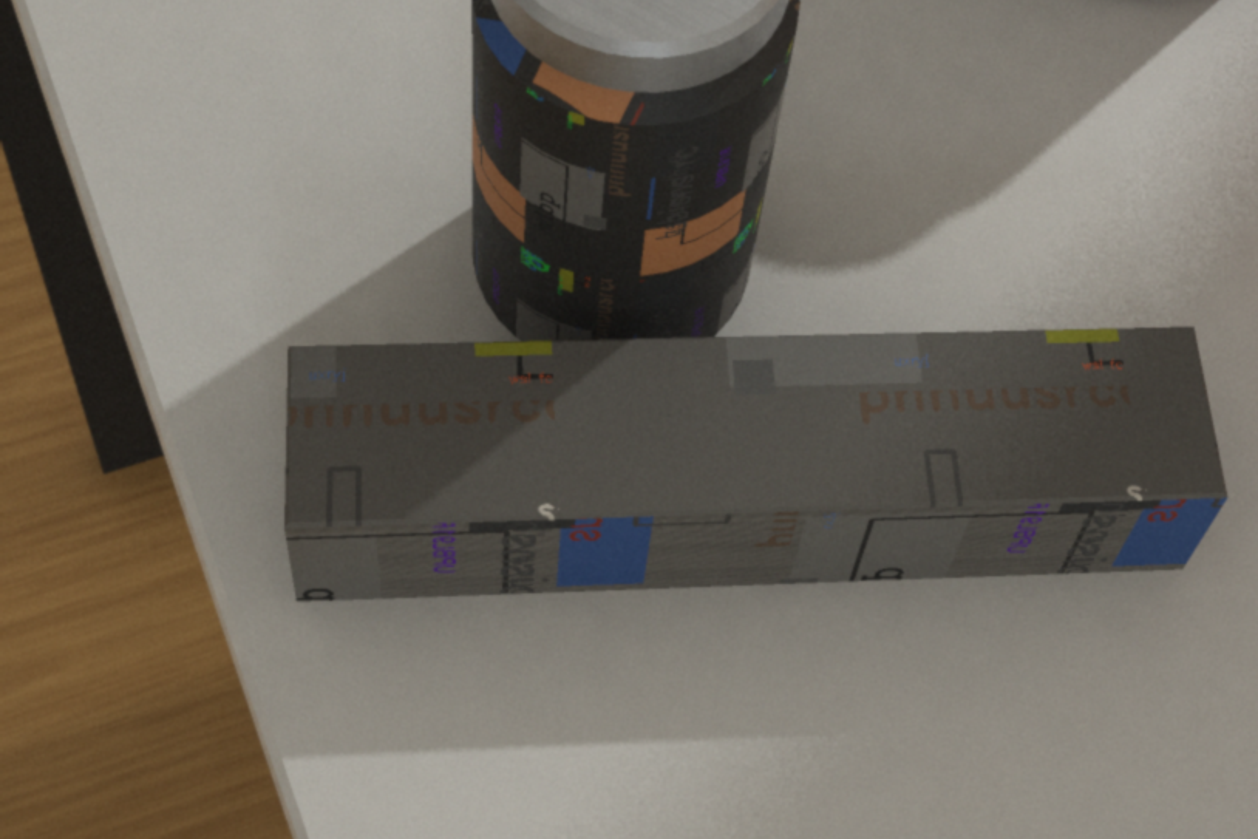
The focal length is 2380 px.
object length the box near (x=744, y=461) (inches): 7.6
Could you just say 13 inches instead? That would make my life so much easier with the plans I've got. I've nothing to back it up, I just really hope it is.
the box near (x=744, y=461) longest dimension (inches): 7.6
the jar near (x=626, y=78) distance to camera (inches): 17.2
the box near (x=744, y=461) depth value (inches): 19.2
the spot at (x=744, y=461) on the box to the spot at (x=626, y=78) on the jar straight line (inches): 3.6
